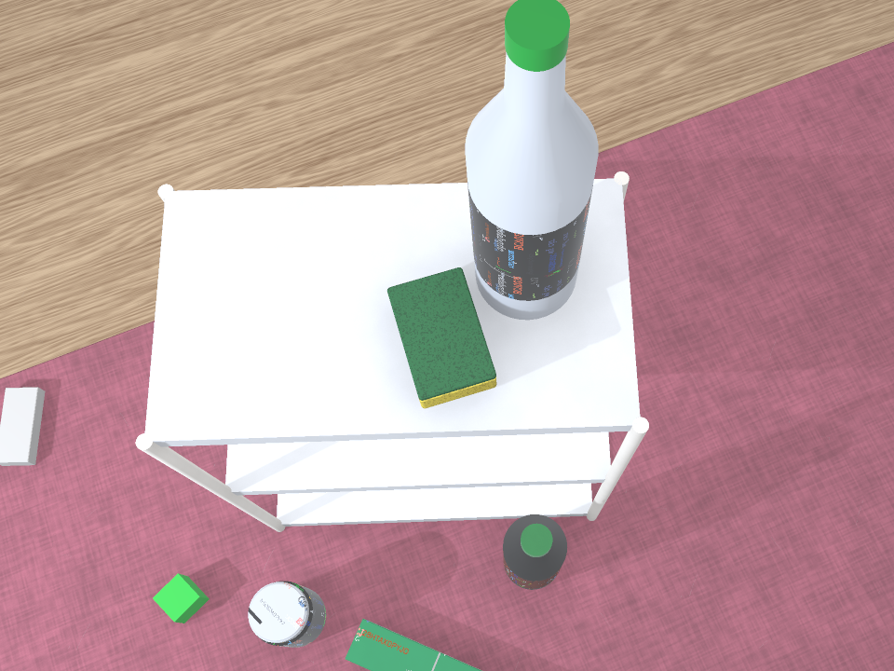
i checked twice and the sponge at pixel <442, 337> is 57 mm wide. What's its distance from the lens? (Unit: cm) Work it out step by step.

Physical size = 5.7 cm (as stated)
Edges: (404, 348), (479, 326)
Size in the image = √((479 − 404)² + (348 − 326)²) = 78 px
Focal length ≈ 990 px
Depth = focal length × physical size / size in the image = 990 × 5.7 / 78 = 72.3 cm
